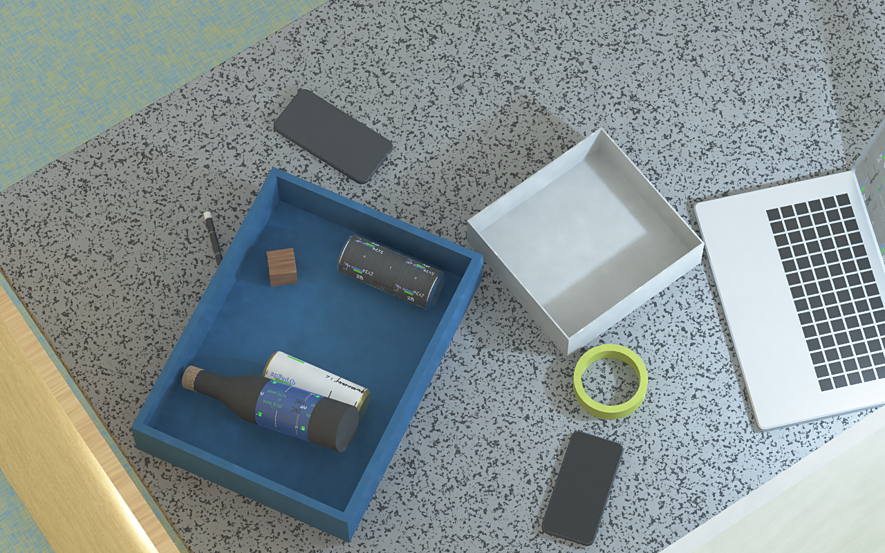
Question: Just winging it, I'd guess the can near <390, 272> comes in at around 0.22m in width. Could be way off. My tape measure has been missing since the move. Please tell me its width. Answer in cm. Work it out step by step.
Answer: Depth ≈ 378.3 cm
Endpoints: (382, 290), (398, 253)
Apparent size = √((398 - 382)² + (290 - 253)²) = 40 px
Focal length ≈ 2940 px
True size = depth · apparent size / focal length = 378.3 · 40 / 2940 = 5.1 cm
